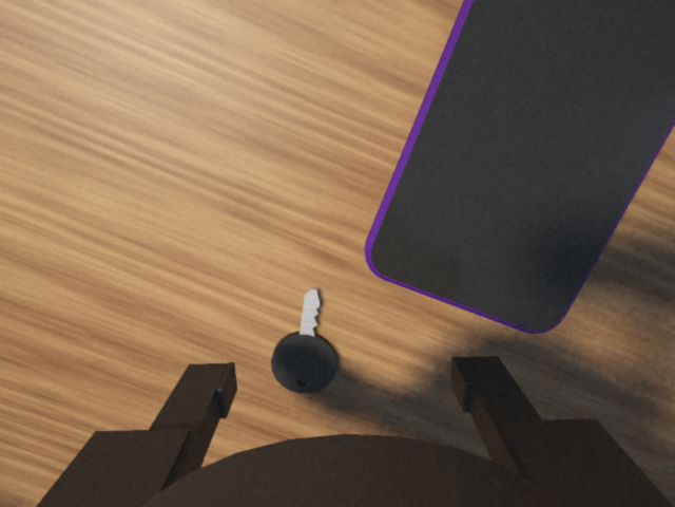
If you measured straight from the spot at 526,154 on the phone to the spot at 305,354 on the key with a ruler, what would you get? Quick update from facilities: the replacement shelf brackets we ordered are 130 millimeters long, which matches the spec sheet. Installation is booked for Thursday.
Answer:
107 millimeters
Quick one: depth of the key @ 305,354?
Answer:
167 millimeters
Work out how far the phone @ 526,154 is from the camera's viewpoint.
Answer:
138 millimeters
